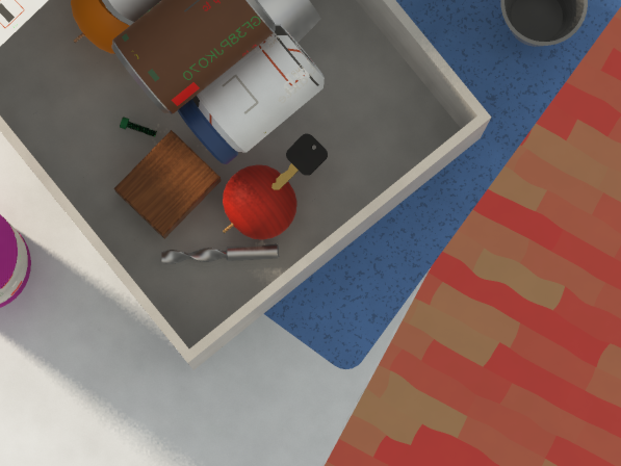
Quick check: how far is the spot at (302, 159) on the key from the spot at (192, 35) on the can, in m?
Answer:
approx 0.17 m
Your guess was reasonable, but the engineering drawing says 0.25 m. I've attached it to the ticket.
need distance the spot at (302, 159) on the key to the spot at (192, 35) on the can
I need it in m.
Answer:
According to the information above, 0.25 m.
